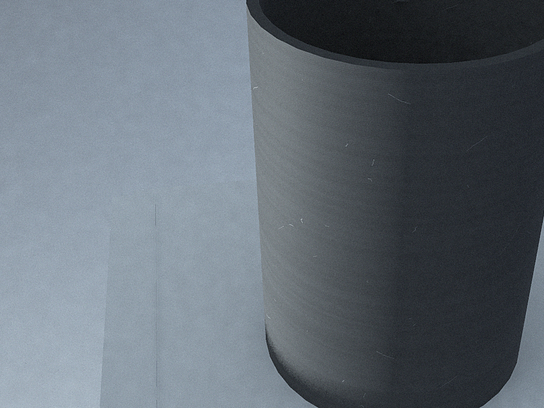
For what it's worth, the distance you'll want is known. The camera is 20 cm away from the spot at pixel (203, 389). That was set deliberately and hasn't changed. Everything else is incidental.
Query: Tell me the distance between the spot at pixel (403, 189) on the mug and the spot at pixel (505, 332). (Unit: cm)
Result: 5.1
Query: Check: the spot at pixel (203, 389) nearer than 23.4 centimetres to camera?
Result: Yes
